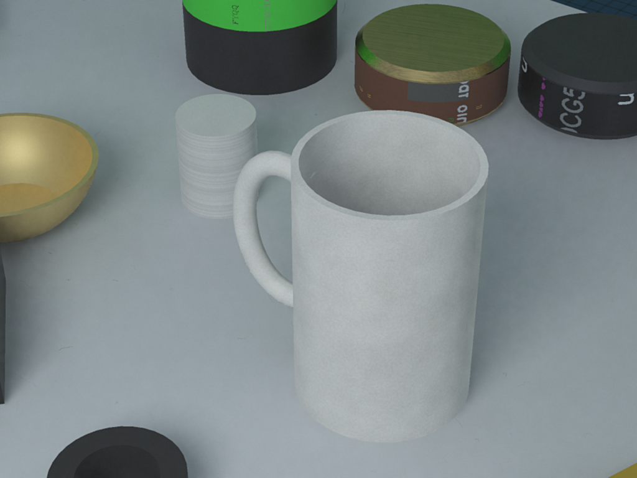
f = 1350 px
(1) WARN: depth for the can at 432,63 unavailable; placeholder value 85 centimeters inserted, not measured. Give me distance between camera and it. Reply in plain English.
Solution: Around 70.9 centimeters.
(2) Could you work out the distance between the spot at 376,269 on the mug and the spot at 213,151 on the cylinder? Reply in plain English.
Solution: I'd say 17.4 centimeters.
